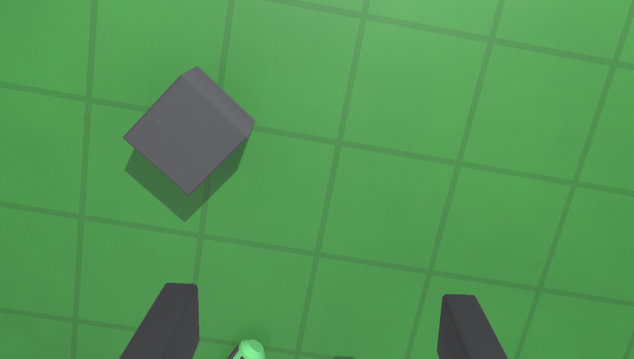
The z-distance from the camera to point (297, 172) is 259 mm.
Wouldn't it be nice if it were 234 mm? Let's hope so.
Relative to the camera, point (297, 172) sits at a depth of 259 mm.
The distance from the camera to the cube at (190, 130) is 217 mm.
